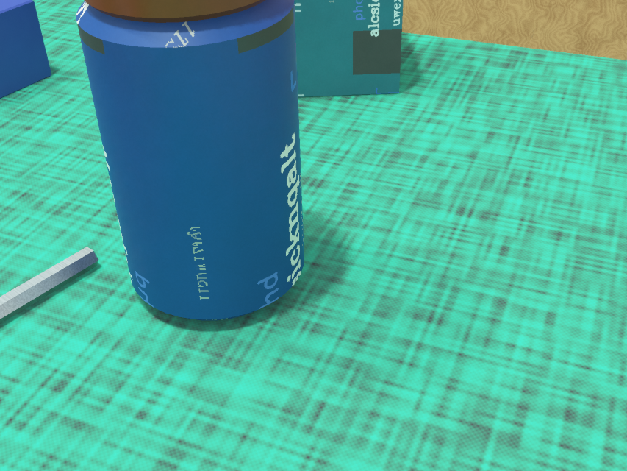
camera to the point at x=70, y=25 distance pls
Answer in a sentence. It's 19.6in away.
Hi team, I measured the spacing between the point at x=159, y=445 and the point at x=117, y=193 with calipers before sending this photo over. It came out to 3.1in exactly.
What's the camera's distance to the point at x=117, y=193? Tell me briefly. Depth: 9.7in.
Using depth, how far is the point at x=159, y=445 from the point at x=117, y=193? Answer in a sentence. The stated value is 3.1in.
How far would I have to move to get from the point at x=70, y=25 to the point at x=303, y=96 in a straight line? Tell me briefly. 7.4in
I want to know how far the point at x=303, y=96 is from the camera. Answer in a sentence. It's 15.9in away.
